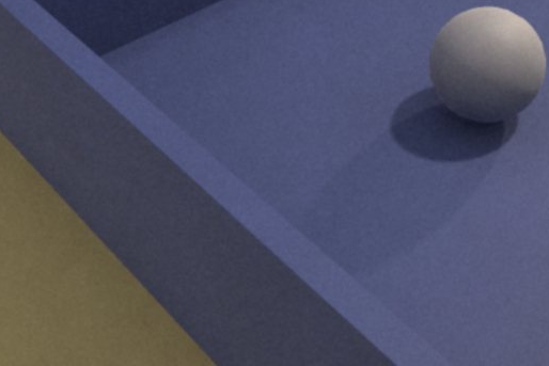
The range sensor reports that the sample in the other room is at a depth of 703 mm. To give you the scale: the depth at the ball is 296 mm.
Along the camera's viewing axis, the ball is 296 mm out.
